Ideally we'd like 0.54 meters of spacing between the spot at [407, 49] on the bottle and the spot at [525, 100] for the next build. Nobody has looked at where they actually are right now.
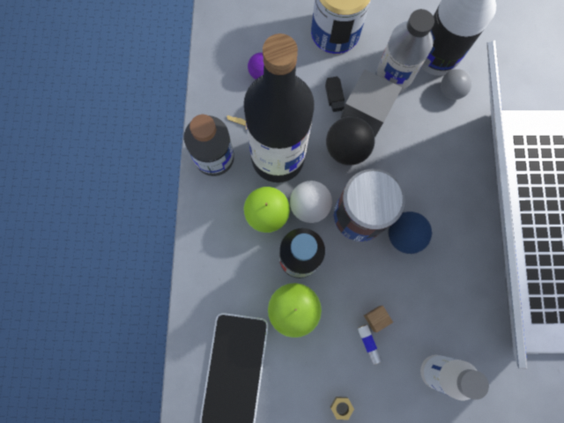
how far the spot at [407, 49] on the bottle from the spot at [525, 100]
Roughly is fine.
approximately 0.23 meters
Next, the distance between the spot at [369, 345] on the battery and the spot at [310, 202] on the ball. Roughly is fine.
approximately 0.2 meters
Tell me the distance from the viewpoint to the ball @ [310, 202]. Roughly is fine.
approximately 0.66 meters
